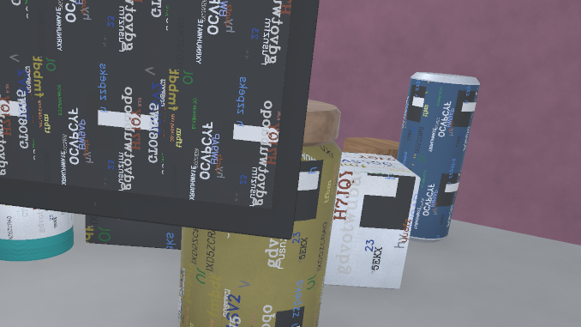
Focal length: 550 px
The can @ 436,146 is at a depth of 43.2 centimeters.
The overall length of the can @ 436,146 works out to 13.3 centimeters.
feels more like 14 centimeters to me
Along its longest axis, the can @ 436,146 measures 13.3 centimeters.
